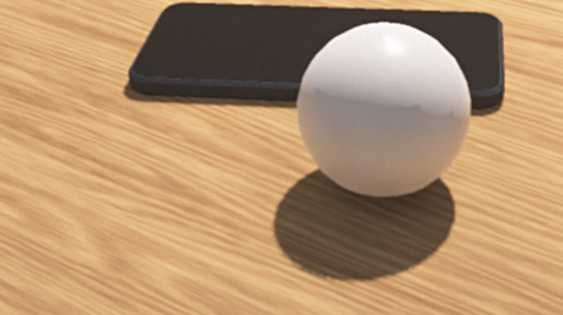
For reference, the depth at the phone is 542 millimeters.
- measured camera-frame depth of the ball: 404 millimeters
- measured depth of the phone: 542 millimeters
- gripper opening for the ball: 67 millimeters
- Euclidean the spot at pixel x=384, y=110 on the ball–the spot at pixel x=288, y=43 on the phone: 148 millimeters
